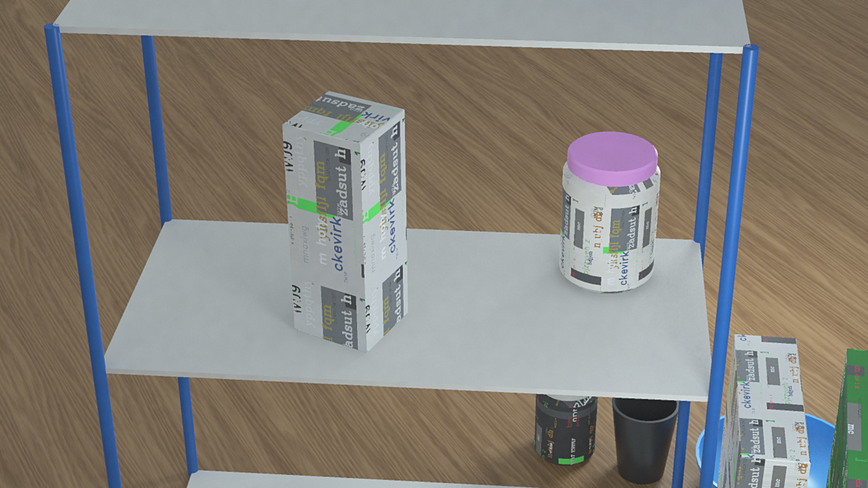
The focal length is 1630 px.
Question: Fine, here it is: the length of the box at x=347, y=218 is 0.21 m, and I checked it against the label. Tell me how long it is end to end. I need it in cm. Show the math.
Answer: True size: about 21.0 cm, as given
Answer: 21.0 cm
